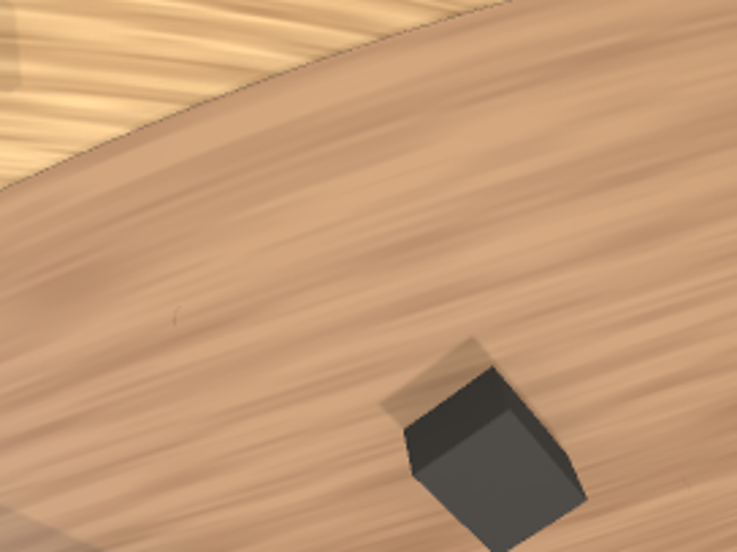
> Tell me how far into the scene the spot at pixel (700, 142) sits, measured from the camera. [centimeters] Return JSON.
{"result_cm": 21.9}
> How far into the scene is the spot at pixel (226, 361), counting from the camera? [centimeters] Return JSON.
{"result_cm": 23.5}
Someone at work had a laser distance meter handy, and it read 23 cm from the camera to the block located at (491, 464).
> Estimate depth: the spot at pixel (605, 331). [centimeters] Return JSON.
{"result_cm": 24.2}
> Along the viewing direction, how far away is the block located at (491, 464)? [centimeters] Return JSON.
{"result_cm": 23}
